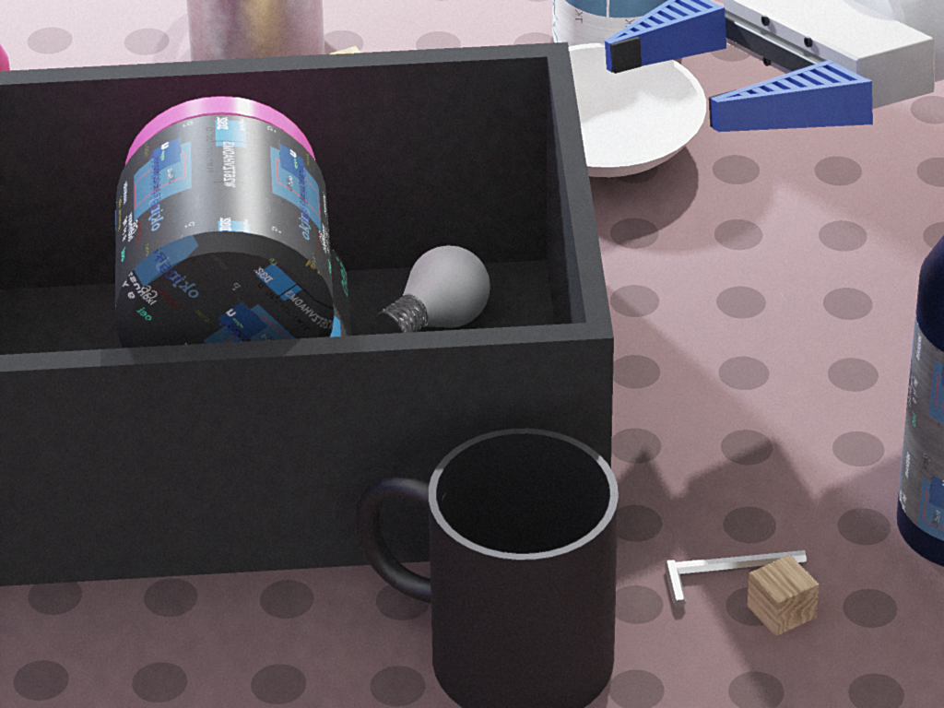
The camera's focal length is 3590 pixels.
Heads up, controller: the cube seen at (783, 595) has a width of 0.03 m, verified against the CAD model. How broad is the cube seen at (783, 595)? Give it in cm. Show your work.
True size = 3.0 cm (as stated)
So the width is 3.0 cm.
